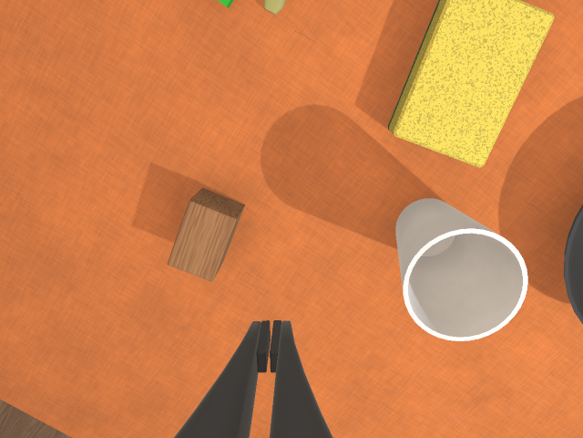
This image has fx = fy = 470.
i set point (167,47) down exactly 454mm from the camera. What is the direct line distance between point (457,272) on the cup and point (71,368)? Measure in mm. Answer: 460mm
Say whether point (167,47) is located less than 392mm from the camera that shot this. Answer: No
